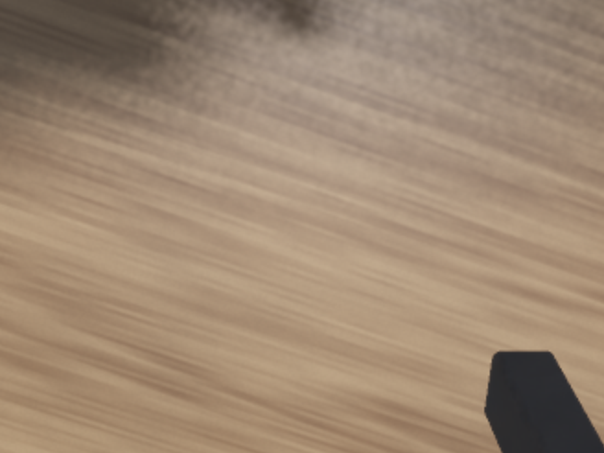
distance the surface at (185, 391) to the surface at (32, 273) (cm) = 4.4
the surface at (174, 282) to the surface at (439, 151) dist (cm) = 6.2
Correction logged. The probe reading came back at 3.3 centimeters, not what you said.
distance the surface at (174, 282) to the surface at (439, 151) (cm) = 3.3
